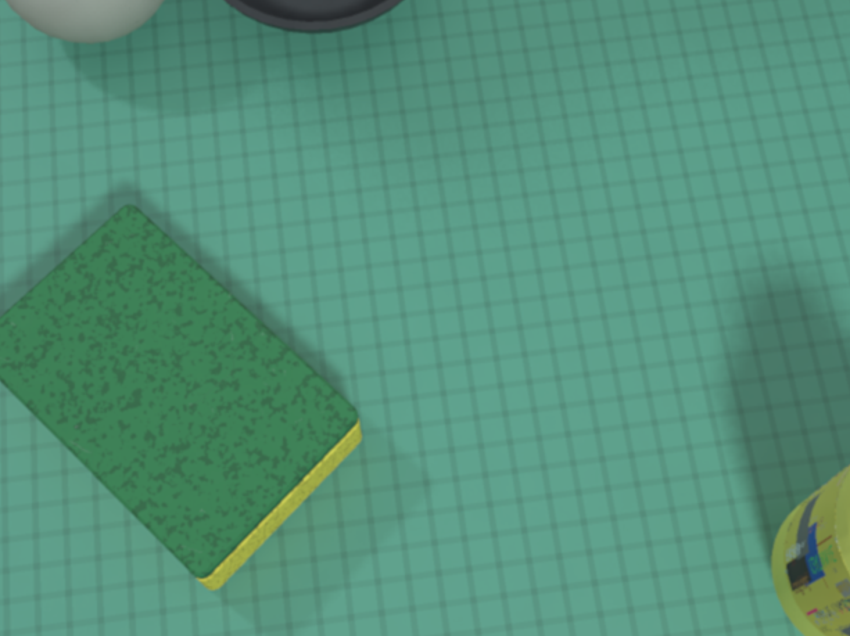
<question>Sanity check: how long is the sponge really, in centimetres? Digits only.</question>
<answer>10.2</answer>
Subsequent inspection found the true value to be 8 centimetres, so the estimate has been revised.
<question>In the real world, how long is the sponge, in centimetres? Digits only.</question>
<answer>8</answer>
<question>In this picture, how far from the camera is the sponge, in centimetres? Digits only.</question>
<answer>31.1</answer>
